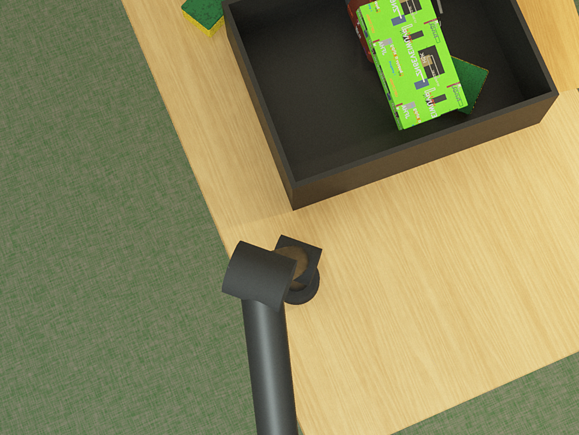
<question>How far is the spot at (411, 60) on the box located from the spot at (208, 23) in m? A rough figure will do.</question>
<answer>Around 0.3 metres, point to point.</answer>
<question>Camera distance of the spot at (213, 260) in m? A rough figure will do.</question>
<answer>Depth: 2.1 metres.</answer>
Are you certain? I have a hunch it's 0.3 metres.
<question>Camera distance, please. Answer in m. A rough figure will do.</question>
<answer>Maybe 2.1 metres.</answer>
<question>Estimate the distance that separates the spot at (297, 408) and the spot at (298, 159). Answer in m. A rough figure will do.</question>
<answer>Approximately 0.4 metres.</answer>
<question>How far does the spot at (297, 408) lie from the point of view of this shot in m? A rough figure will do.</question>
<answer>That's 1.4 metres.</answer>
